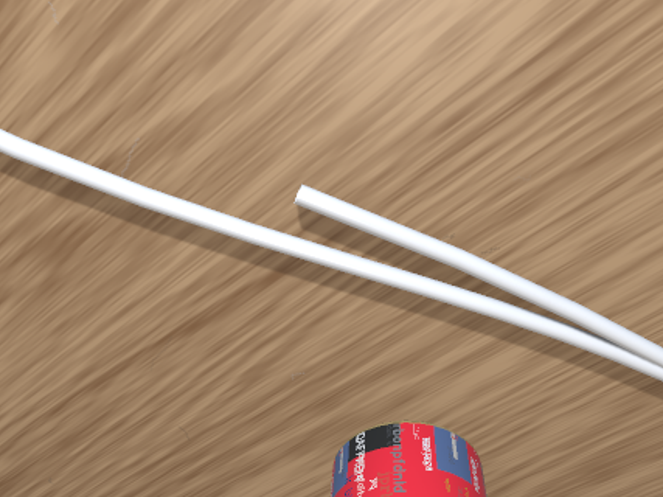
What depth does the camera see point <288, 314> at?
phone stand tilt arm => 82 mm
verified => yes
Approx. 232 mm.
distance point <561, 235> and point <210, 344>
Approx. 137 mm.
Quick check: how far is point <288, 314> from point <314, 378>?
Approx. 34 mm.
